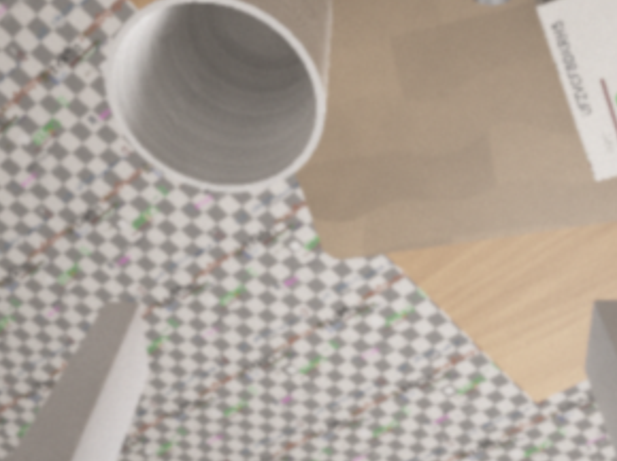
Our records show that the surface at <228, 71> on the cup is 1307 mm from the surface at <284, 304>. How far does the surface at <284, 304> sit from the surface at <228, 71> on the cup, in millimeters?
1307

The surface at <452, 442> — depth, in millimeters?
1878

